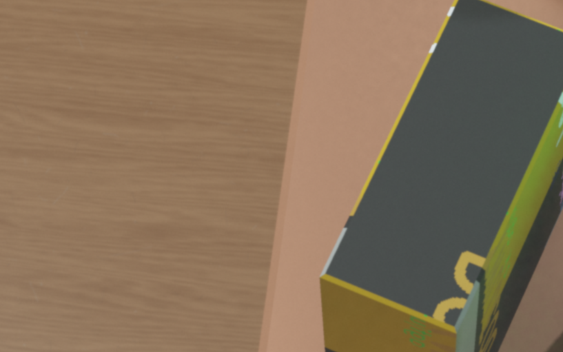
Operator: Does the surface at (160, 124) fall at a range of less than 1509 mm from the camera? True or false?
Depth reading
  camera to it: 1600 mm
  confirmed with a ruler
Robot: False
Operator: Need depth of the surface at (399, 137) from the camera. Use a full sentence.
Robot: The camera is separated from the surface at (399, 137) by 560 mm.
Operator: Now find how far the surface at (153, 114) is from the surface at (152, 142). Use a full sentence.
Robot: The segment joining the surface at (152, 142) and the surface at (153, 114) has a length of 20 mm.
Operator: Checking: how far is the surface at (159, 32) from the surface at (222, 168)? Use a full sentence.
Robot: Going straight from the surface at (159, 32) to the surface at (222, 168) covers 106 mm.
